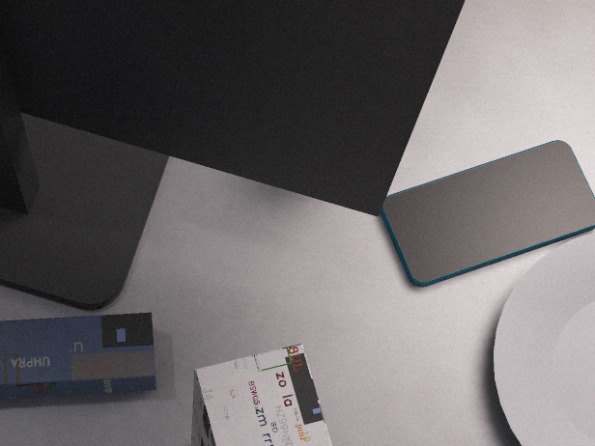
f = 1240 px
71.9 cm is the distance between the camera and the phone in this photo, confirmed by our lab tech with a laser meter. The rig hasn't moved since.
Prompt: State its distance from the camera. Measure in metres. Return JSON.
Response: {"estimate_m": 0.719}

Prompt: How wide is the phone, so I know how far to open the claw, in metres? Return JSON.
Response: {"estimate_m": 0.059}

